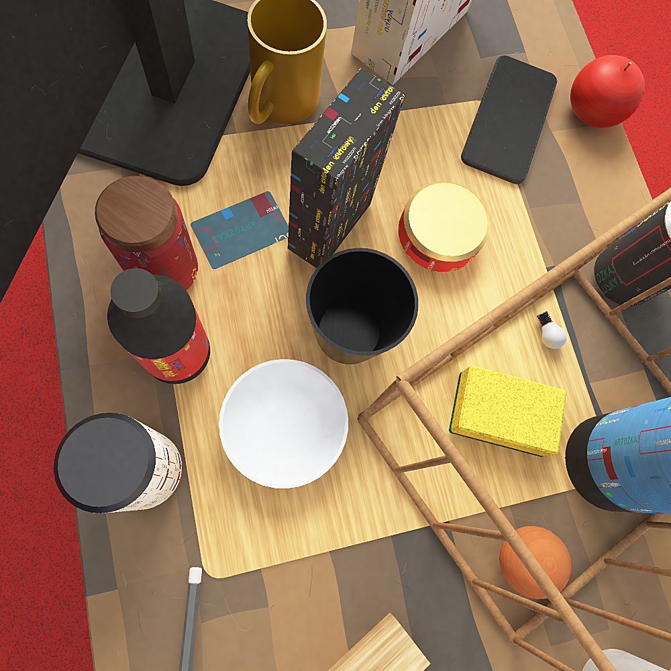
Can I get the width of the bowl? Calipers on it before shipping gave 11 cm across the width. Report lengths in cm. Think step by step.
Real size ≈ 11.0 cm (as stated)
There's nothing to calculate: the width is 11.0 cm.
